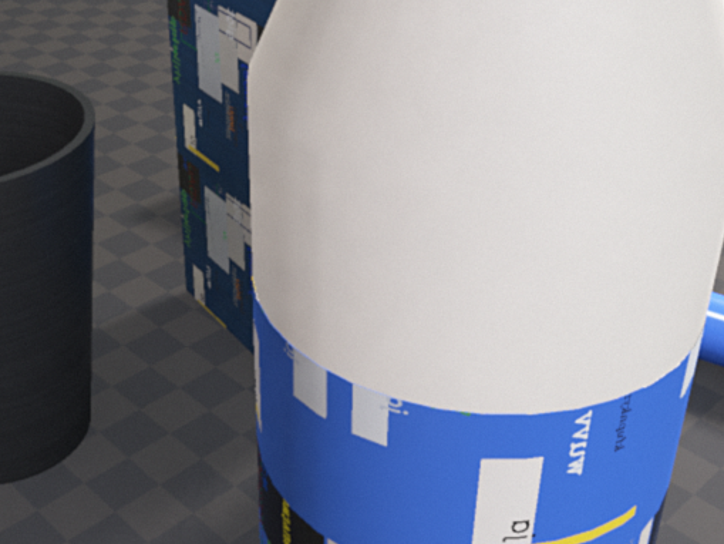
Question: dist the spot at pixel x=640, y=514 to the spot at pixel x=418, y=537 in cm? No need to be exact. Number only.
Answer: 4

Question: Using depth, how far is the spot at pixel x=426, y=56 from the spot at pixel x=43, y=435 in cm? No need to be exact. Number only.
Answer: 25

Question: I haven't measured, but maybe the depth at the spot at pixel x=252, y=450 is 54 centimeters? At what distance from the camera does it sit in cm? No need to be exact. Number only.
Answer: 37

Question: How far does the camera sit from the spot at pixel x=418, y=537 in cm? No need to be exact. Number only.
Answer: 17

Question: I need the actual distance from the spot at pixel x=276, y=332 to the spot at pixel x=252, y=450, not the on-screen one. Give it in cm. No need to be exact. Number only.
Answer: 20

